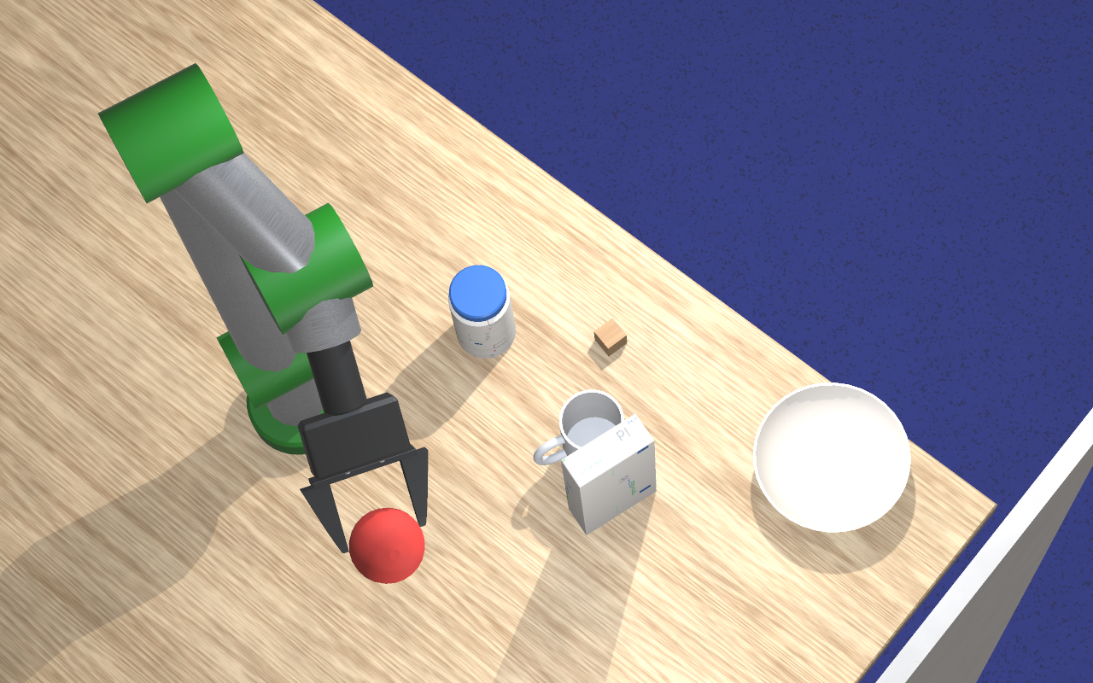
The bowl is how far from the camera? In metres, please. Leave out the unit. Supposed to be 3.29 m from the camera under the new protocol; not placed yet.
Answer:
2.63
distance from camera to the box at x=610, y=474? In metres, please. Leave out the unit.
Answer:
2.47
